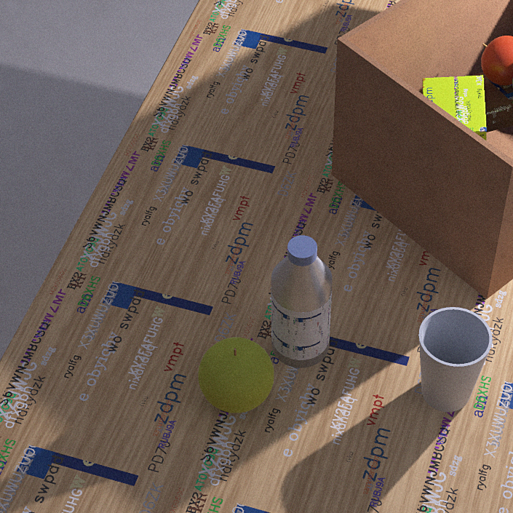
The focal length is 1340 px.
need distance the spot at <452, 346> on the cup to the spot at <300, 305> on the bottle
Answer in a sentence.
The 3D distance between the spot at <452, 346> on the cup and the spot at <300, 305> on the bottle comes to 0.18 m.
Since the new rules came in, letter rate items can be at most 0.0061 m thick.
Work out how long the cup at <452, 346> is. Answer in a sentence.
The span of the cup at <452, 346> along its longest direction is 0.11 m.
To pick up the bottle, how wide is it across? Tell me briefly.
Width-wise, the bottle comes in at 0.06 m.
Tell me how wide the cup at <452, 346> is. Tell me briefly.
The true width of the cup at <452, 346> is 0.07 m.
